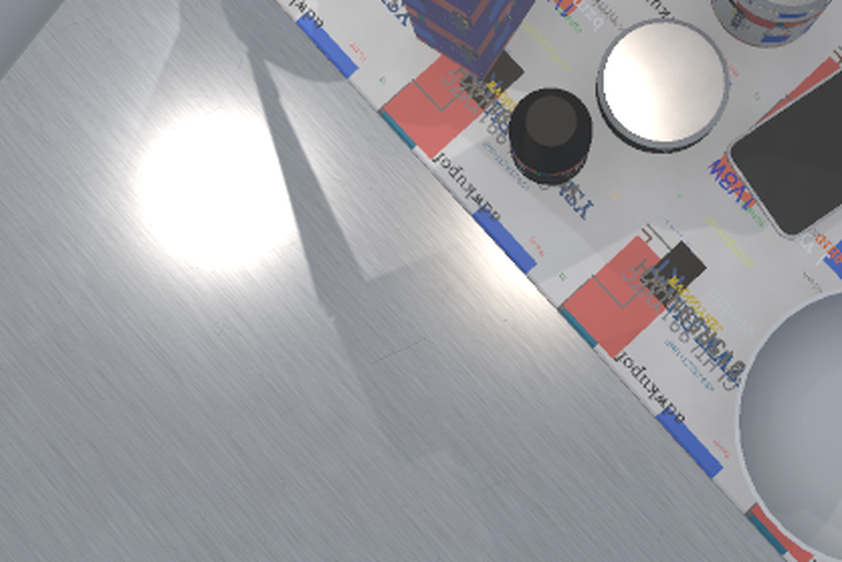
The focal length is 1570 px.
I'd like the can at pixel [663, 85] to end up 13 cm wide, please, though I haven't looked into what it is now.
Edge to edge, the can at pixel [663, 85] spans 8.4 cm.
